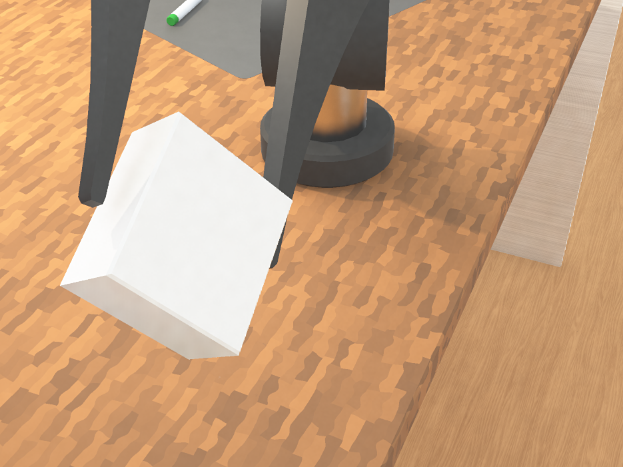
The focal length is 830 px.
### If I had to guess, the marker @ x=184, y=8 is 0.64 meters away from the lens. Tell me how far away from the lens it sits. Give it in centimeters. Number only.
106.6

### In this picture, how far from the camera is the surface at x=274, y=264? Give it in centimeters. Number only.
25.9

